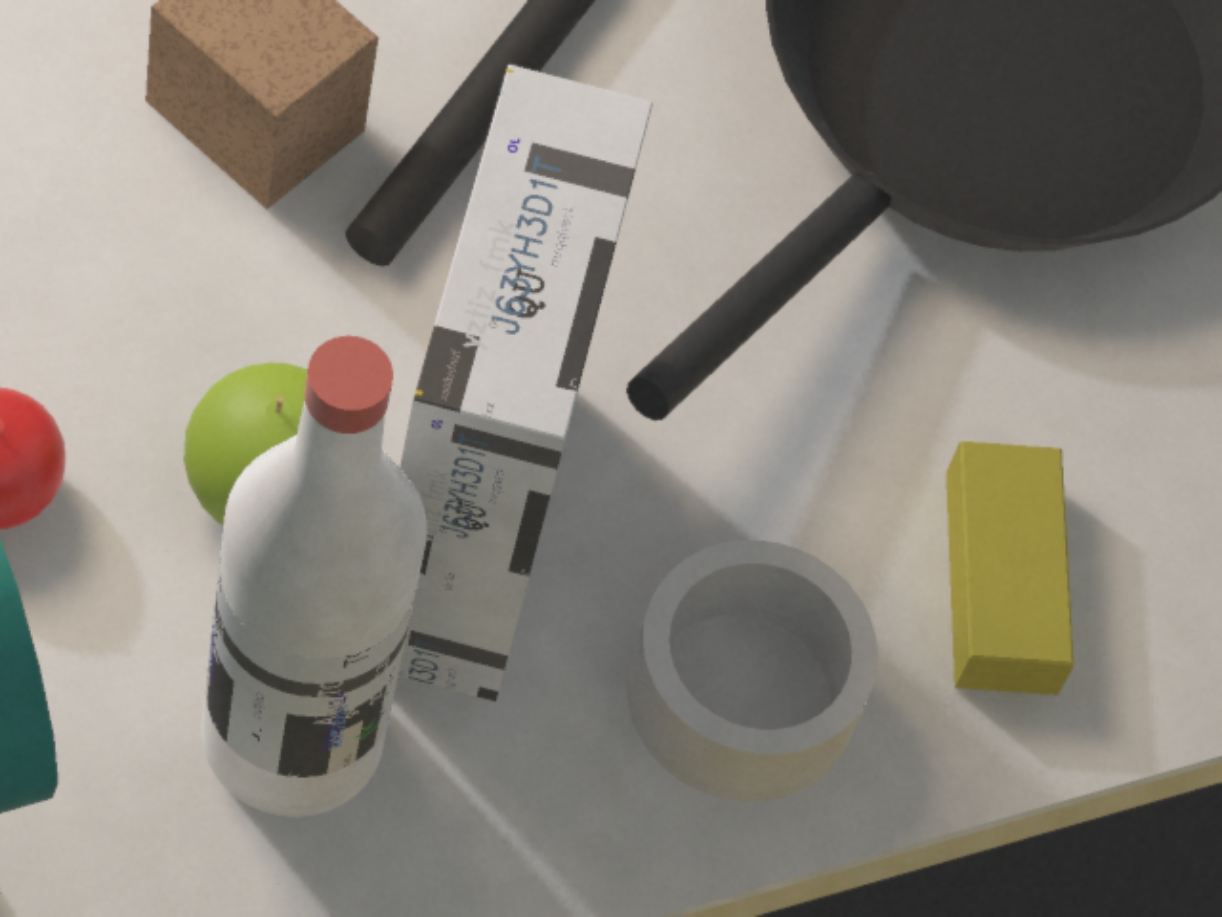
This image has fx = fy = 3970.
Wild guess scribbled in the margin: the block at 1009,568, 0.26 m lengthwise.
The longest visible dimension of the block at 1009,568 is 0.11 m.
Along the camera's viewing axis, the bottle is 1.46 m out.
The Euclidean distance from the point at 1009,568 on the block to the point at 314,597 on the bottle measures 0.36 m.
